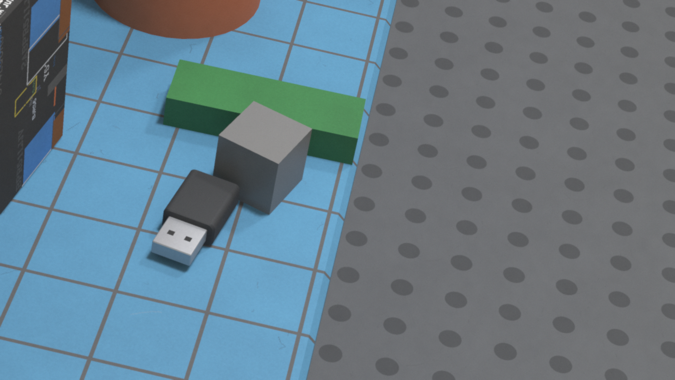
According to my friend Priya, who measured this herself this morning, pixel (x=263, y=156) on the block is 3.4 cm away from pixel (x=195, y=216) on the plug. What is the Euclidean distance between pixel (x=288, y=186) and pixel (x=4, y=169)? 10.9 cm
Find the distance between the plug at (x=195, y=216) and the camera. 60.1 cm
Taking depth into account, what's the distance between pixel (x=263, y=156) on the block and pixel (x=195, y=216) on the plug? 3.4 cm
